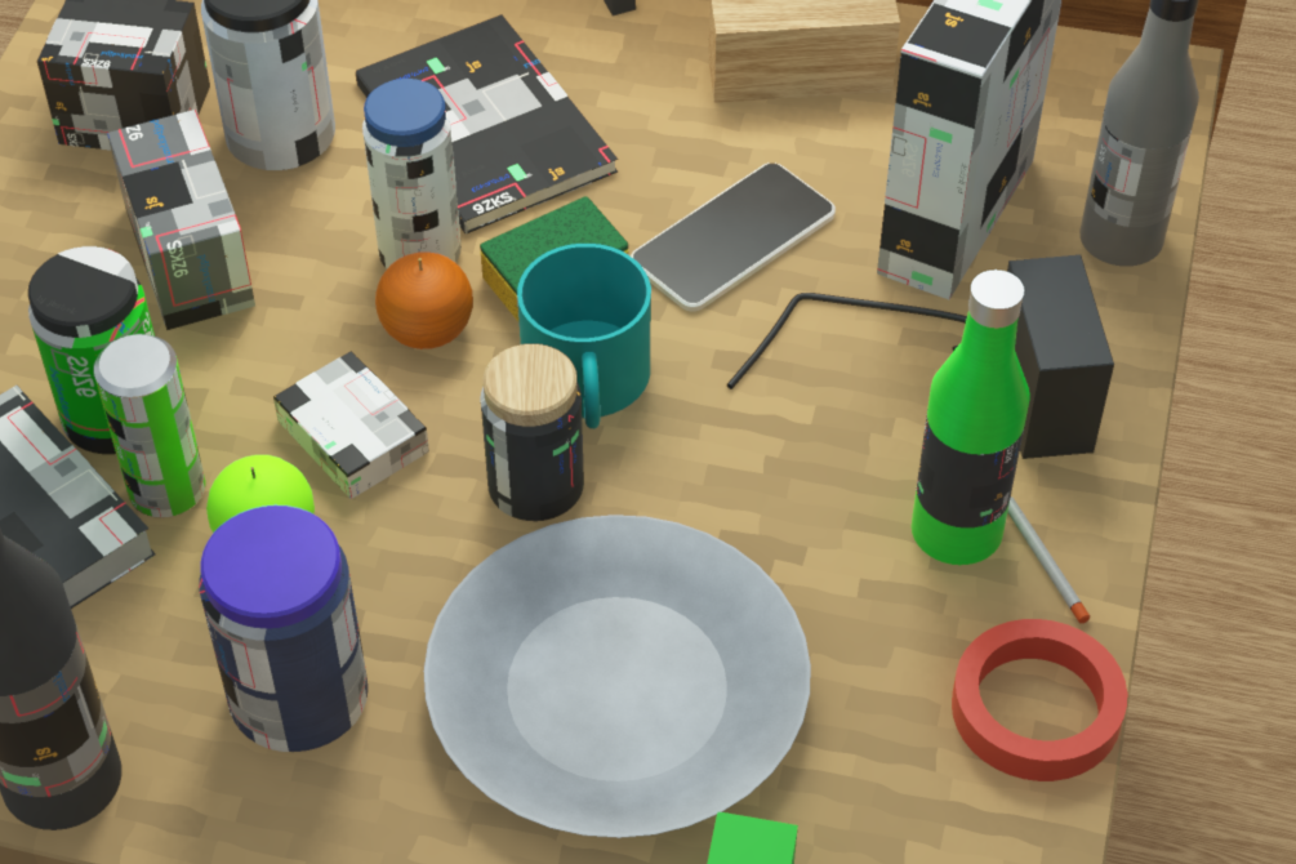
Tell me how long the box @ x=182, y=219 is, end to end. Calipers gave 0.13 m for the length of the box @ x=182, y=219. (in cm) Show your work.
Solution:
Physical span = 13.0 cm (from the question)
No estimate is needed, so the answer is 13.0 cm.
